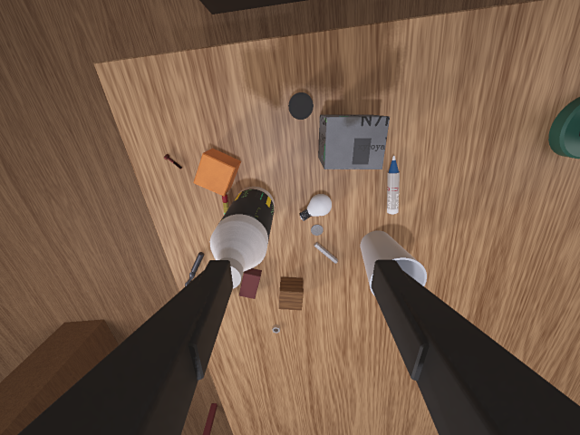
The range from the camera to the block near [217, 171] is 0.352 m.
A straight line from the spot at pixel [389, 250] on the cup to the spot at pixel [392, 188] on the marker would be 0.101 m long.
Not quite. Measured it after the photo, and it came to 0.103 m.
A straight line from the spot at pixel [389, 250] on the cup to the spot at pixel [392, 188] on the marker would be 0.103 m long.
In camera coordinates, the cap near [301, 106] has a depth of 0.344 m.
